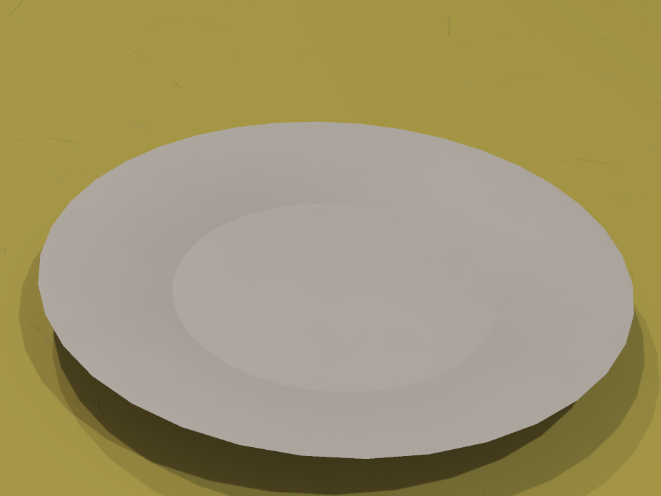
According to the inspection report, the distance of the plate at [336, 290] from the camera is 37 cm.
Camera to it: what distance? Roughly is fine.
37 cm

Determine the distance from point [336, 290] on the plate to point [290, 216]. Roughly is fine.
5 cm

